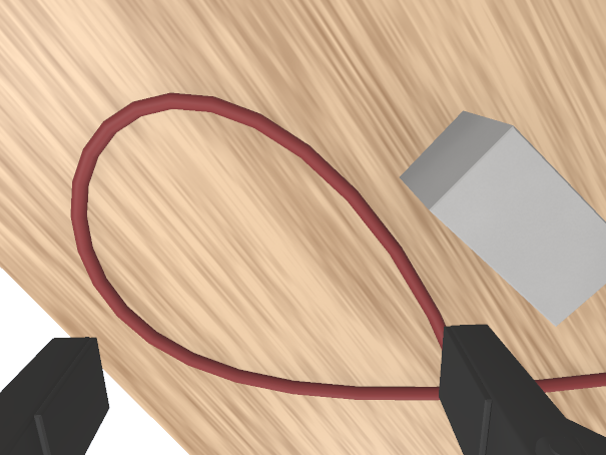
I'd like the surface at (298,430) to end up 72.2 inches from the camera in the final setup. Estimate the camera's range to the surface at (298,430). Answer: Estimated at 10.8 inches.
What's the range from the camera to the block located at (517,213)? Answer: The block located at (517,213) sits about 7.1 inches away.
